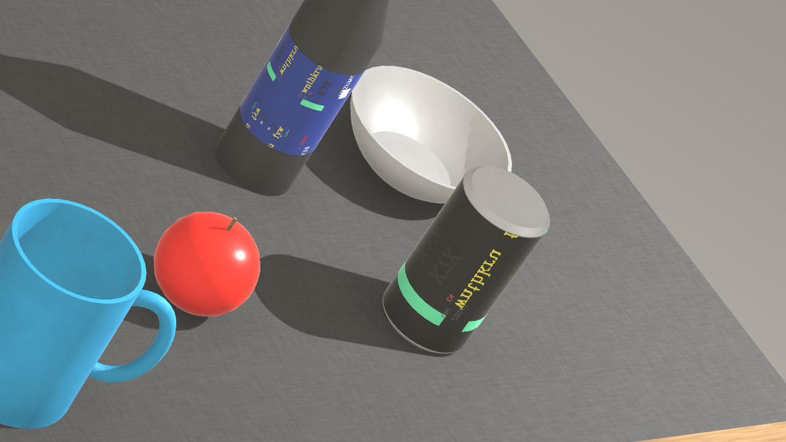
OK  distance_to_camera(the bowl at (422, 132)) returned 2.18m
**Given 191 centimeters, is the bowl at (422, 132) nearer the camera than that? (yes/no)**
no

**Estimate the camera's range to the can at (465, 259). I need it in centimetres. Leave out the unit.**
192

